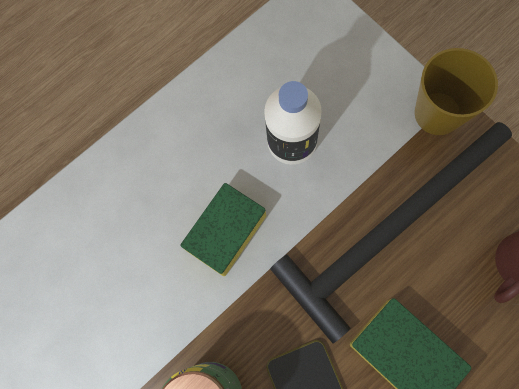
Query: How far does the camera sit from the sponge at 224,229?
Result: I'd estimate 24.7 in.
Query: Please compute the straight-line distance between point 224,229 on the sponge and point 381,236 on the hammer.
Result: Roughly 7.1 in.
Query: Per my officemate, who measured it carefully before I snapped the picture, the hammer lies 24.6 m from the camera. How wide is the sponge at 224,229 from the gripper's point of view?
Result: Roughly 2.5 in.
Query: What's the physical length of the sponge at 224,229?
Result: It's about 3.6 in long.
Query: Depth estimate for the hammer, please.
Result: Roughly 24.6 in. The 24.6 m figure must have the wrong number or unit.
